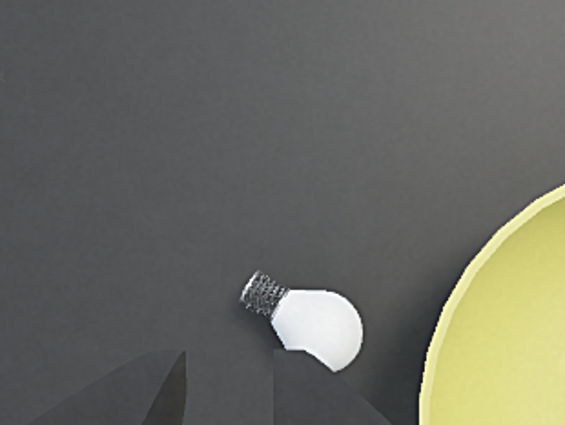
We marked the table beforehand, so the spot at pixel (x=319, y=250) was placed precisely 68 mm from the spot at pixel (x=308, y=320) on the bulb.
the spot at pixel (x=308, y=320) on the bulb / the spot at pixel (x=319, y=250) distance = 68 mm
